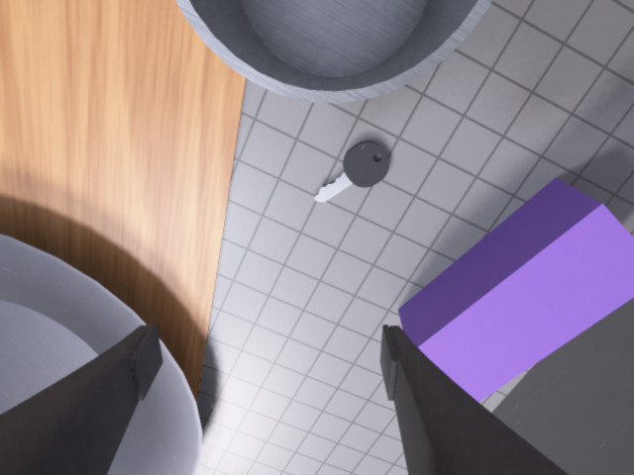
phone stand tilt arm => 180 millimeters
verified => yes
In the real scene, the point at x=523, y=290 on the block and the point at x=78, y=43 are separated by 226 millimeters, point to point.
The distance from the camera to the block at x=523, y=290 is 182 millimeters.
